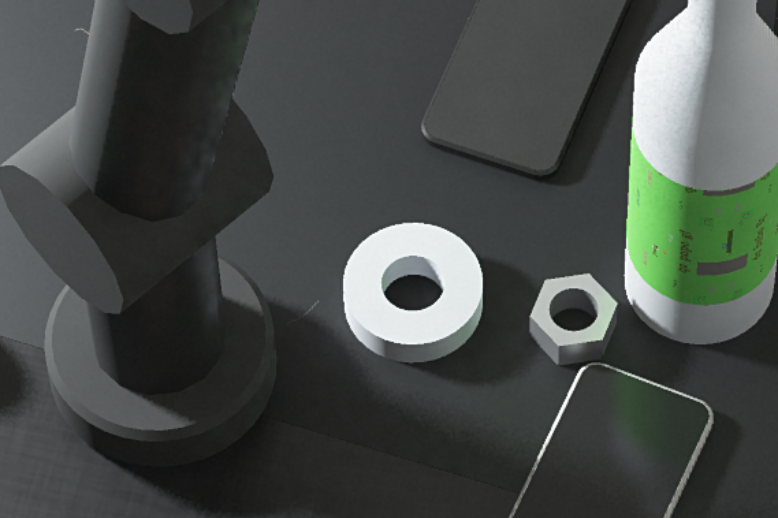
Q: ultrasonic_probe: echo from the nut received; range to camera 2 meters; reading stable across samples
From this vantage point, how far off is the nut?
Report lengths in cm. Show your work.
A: Depth ≈ 200.0 cm, as given
Answer: 200.0 cm
